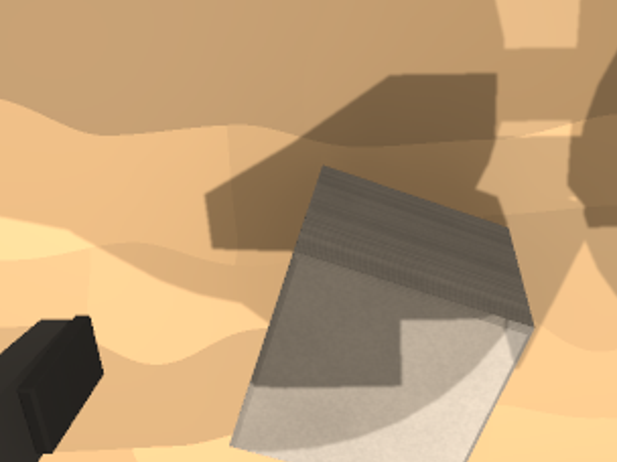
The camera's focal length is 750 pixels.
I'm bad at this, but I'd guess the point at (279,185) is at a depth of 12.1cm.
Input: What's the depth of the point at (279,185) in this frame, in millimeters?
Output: Approximately 151mm.
